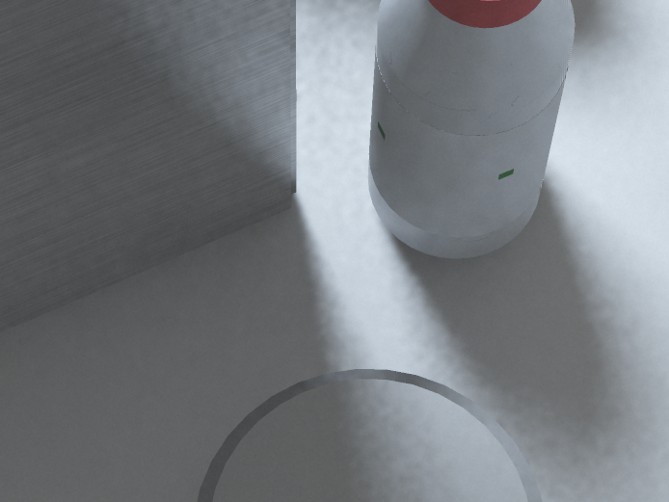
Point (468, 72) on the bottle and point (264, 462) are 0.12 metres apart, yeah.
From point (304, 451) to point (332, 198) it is 0.098 metres.
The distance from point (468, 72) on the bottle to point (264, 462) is 0.12 metres.
